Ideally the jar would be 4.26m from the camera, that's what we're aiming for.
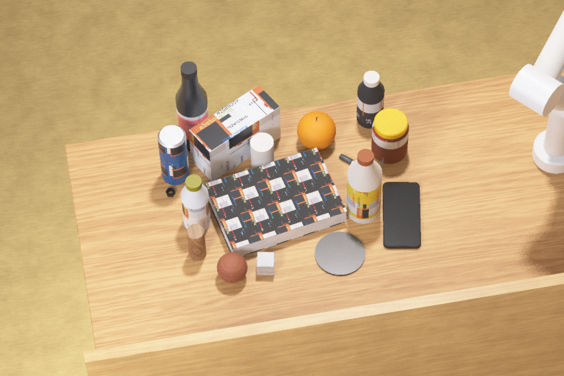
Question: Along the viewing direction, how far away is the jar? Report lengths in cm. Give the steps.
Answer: Actual size ≈ 6.9 cm
Edges: (371, 134), (408, 137)
Size in the image = √((408 − 371)² + (137 − 134)²) = 37 px
Focal length ≈ 1950 px
Distance from the camera = focal length × actual size ÷ size in the image = 1950 × 6.9 ÷ 37 = 363.6 cm
